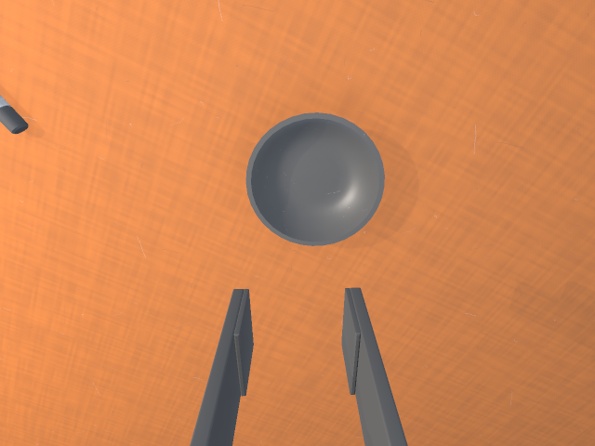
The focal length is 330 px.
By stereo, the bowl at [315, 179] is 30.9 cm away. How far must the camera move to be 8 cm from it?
22.9 cm.
